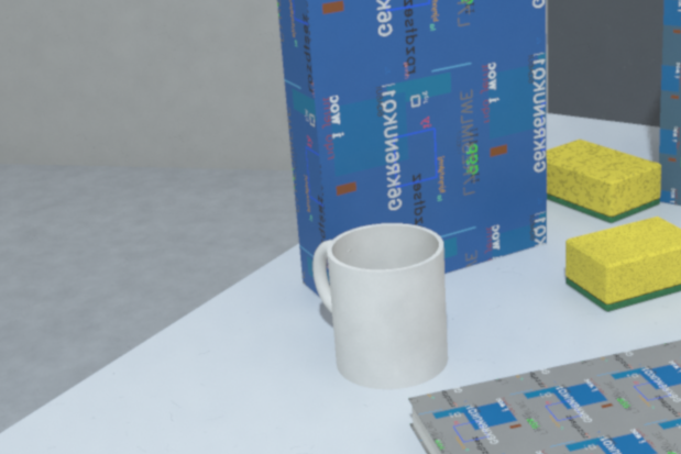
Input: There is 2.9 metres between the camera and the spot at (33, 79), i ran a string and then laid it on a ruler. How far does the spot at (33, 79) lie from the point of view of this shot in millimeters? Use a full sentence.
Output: The camera is separated from the spot at (33, 79) by 2900 mm.
